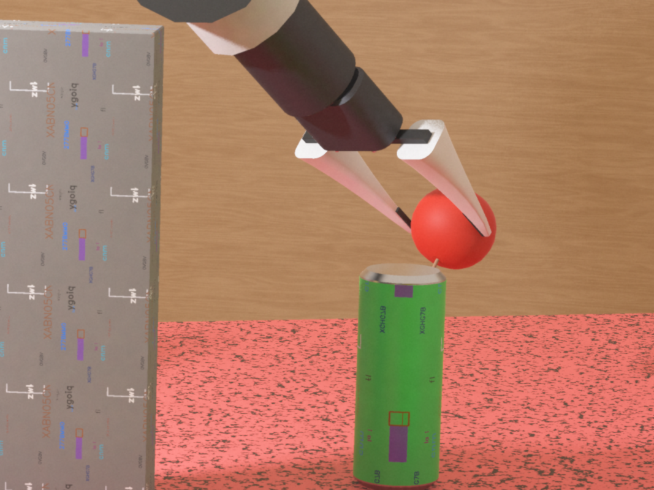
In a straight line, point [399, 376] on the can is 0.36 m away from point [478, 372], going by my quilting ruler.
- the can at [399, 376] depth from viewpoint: 1.47 m
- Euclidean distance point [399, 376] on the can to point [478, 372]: 0.36 m
